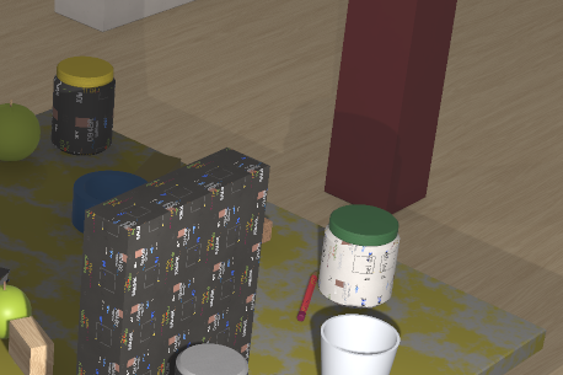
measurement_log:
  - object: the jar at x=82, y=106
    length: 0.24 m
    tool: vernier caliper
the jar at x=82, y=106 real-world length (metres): 0.24
